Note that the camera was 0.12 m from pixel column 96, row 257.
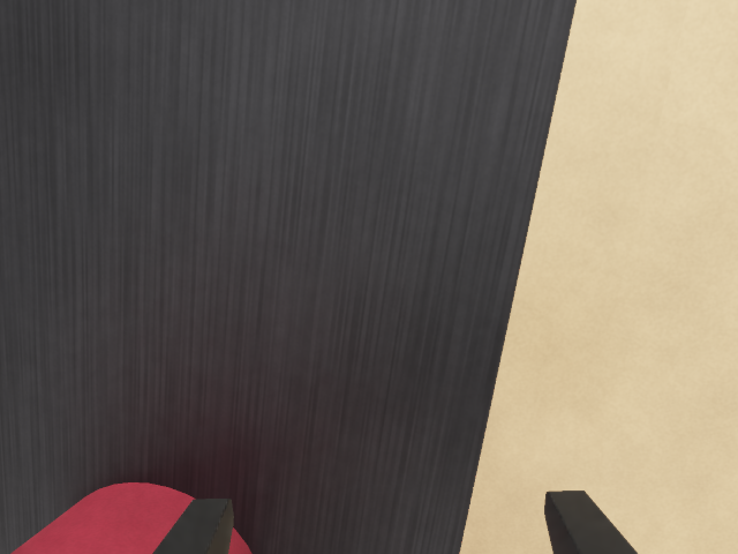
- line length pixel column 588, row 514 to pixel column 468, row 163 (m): 0.052
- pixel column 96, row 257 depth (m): 0.12
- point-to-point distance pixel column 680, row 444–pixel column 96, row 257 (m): 0.103
